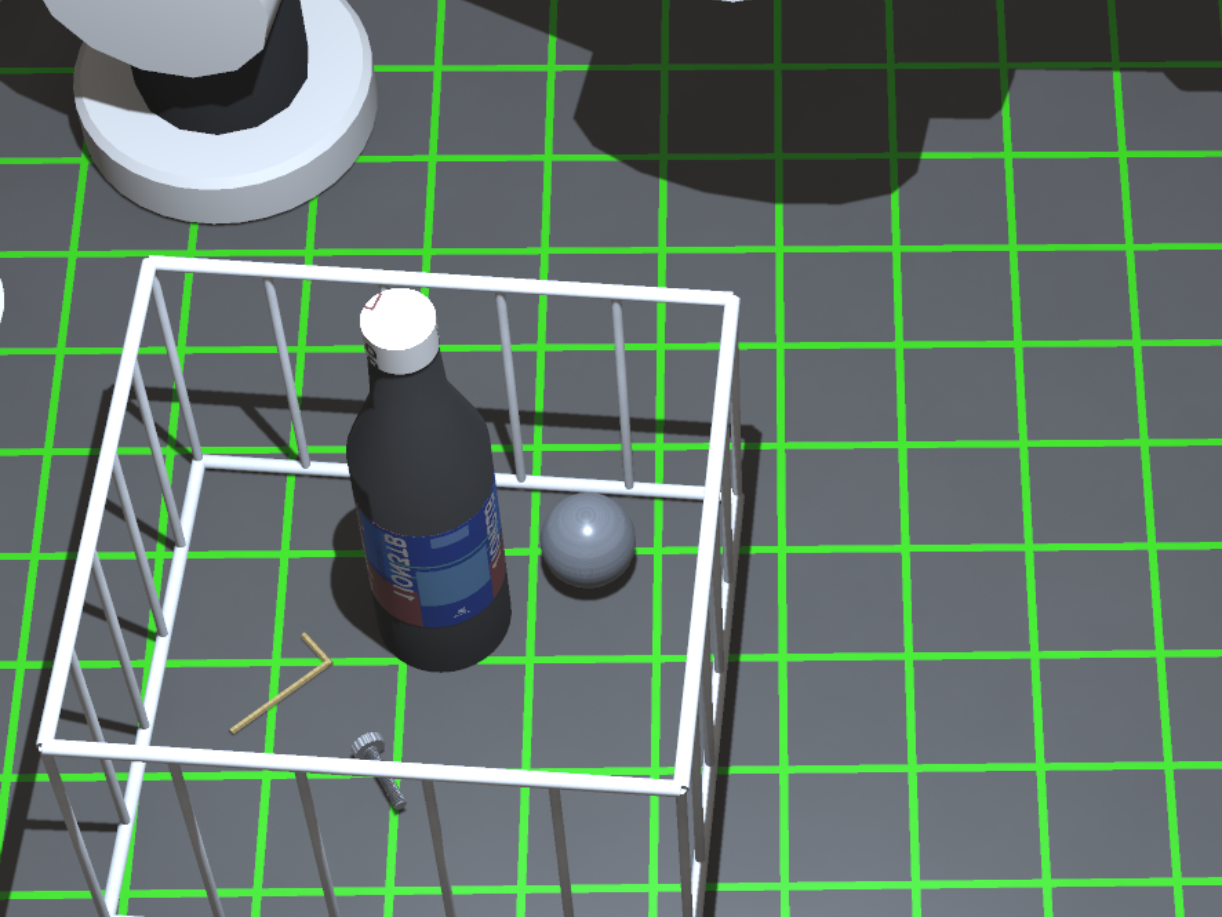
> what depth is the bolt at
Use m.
1.58 m.
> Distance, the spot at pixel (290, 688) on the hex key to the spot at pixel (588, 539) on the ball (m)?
0.15 m.
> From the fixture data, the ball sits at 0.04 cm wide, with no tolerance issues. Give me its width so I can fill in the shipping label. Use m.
About 0.04 m, going by the photo. Is 0.04 cm a typo?
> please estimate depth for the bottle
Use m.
1.5 m.
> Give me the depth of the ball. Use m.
1.61 m.
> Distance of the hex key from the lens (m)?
1.61 m.
